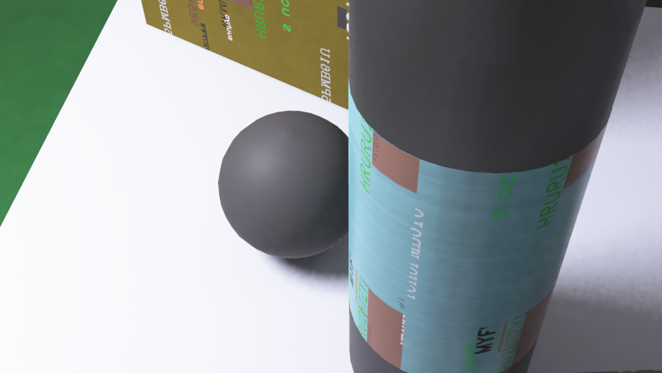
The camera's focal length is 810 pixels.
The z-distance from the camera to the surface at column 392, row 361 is 29.5 cm.
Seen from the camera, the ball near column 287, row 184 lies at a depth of 33.3 cm.
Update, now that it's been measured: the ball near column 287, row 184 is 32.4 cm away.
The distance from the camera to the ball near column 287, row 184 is 32.4 cm.
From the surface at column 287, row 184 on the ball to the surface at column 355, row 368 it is 7.9 cm.
